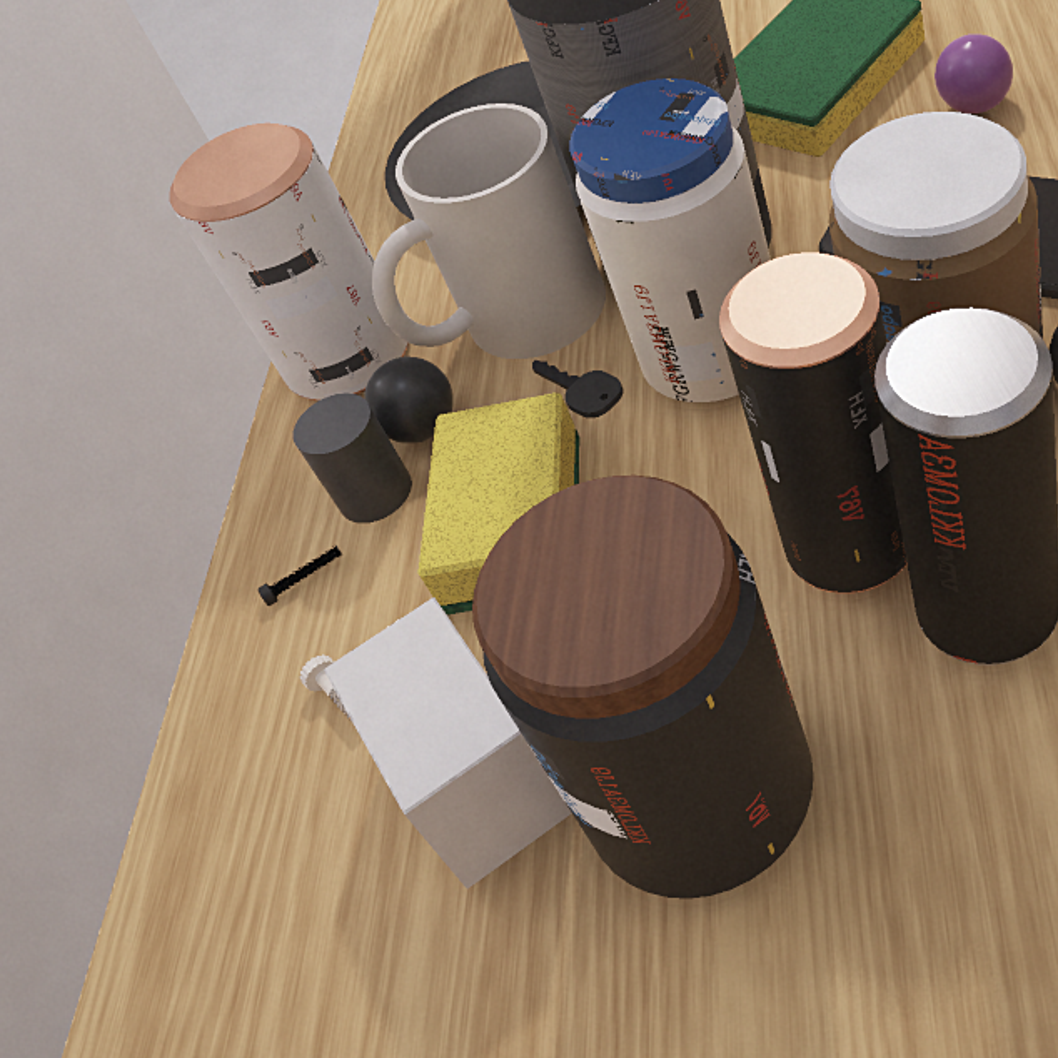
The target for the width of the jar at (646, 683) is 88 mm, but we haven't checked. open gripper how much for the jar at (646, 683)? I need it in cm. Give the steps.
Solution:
Distance from the camera ≈ 38.4 cm
Edge pixels: (522, 731), (775, 646)
Span in the image = √((775 - 522)² + (731 - 646)²) = 267 px
Focal length ≈ 1340 px
Physical span = distance from the camera × span in the image / focal length = 38.4 × 267 / 1340 = 7.7 cm
